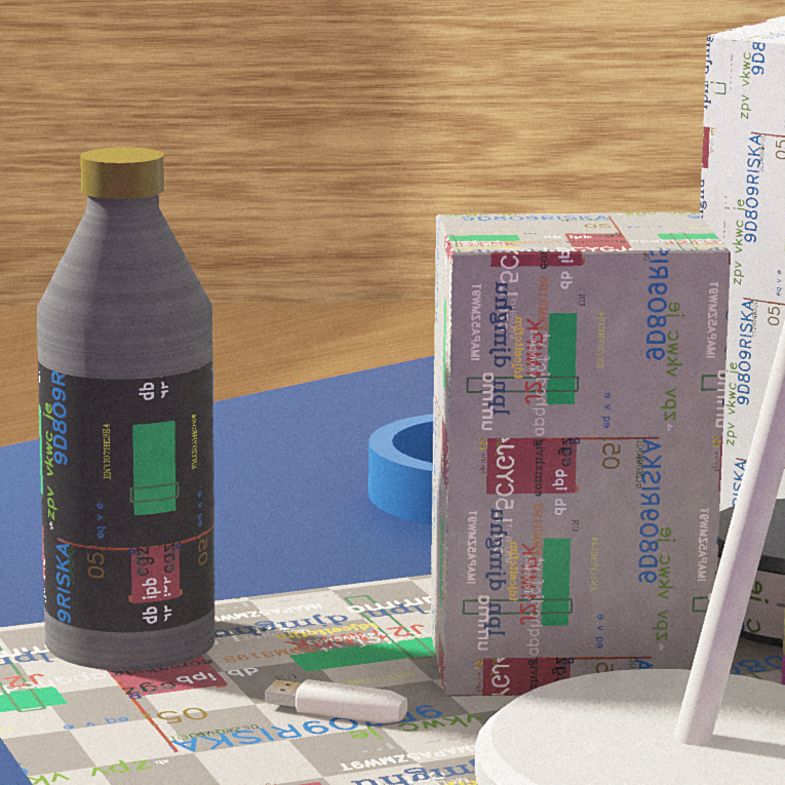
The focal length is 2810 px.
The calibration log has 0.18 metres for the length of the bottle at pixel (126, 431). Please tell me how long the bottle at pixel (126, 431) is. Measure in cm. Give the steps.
True size ≈ 18.0 cm, as given
No estimate is needed, so the answer is 18.0 cm.
